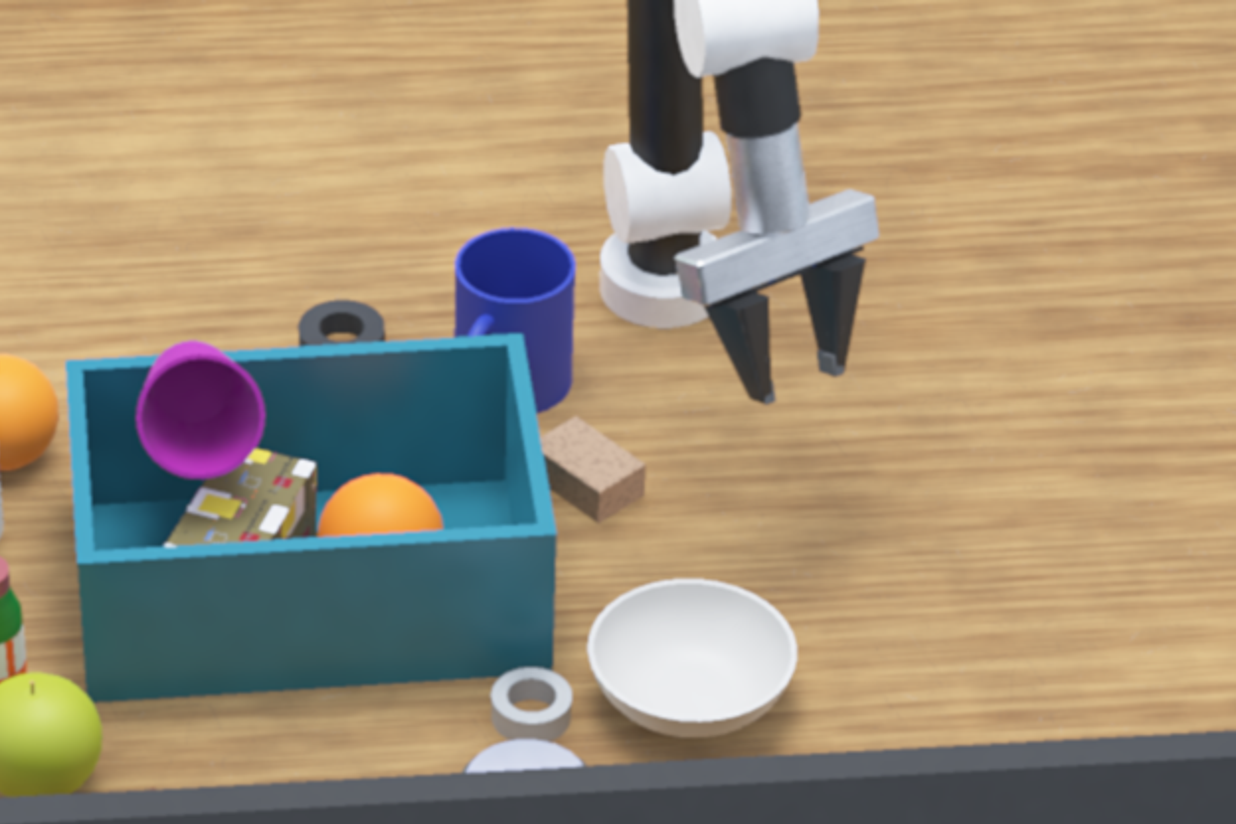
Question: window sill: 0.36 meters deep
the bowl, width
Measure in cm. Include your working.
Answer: Distance ≈ 297.1 cm
Edge pixels: (590, 658), (795, 658)
Span in the image = 795 − 590 = 205 px
Focal length ≈ 4660 px
Physical span = distance × span in the image ÷ focal length = 297.1 × 205 ÷ 4660 = 13.1 cm
